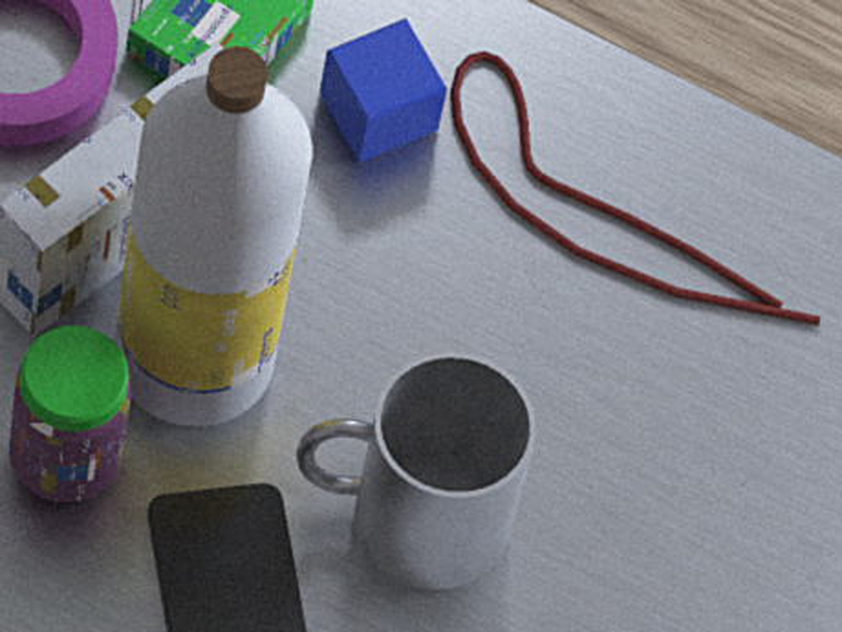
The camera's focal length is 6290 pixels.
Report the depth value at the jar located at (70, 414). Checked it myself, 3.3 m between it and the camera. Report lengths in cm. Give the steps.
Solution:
Distance ≈ 330.0 cm (your figure)
So the depth is 330.0 cm.
